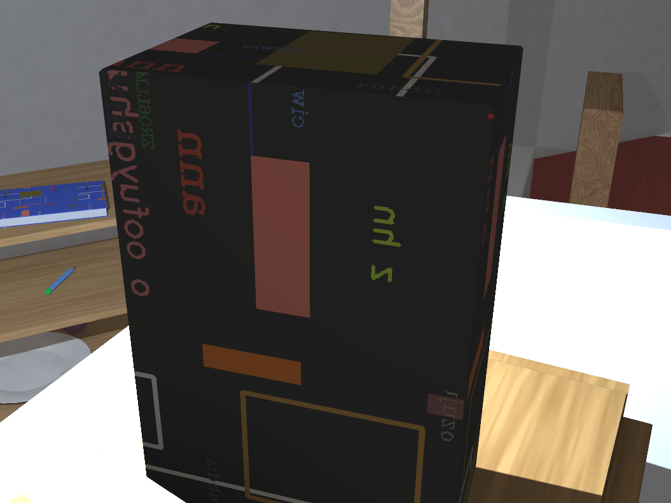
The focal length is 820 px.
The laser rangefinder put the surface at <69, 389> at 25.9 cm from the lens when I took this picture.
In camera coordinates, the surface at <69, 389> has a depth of 25.9 cm.
